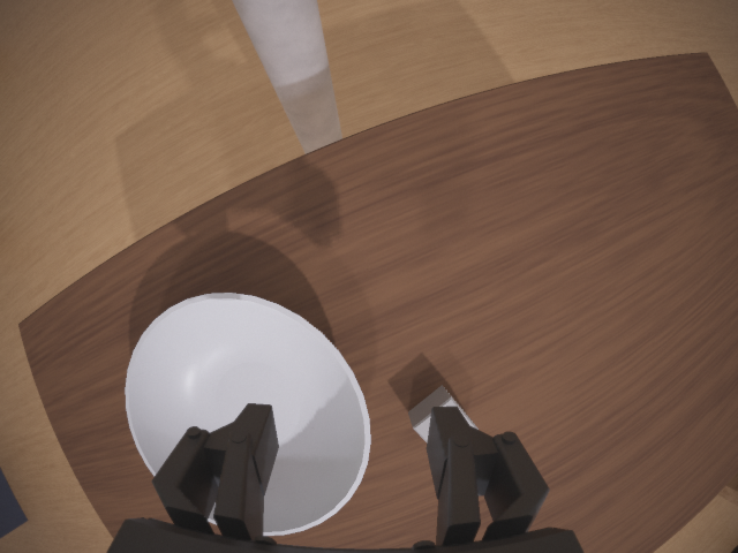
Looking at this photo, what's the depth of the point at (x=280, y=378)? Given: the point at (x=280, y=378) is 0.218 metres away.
0.218 metres.
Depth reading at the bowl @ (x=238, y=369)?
About 0.218 metres.
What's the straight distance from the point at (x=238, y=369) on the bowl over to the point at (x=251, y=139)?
About 0.913 metres.
